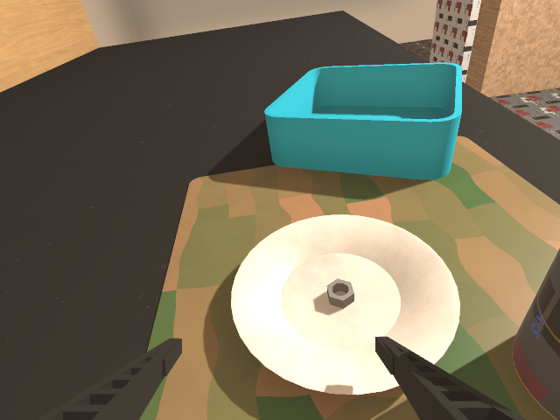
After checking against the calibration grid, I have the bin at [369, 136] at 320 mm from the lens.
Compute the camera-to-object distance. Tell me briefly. It's 320 mm.
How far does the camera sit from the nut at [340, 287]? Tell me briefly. The depth is 222 mm.
